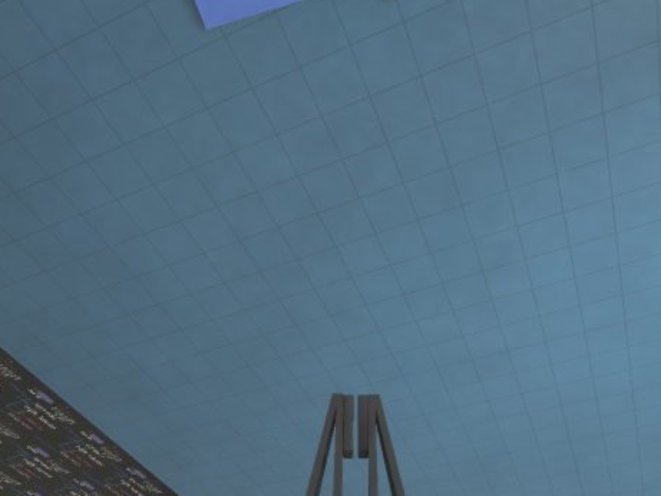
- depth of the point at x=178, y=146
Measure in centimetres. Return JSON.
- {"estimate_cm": 28}
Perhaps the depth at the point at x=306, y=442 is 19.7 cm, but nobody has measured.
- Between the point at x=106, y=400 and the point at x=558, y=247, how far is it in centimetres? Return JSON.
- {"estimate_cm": 35.7}
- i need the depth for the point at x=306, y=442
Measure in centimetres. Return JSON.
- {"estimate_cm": 44}
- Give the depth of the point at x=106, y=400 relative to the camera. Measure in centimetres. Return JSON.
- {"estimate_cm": 41.5}
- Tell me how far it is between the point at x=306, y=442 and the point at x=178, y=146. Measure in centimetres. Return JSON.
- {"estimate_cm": 28}
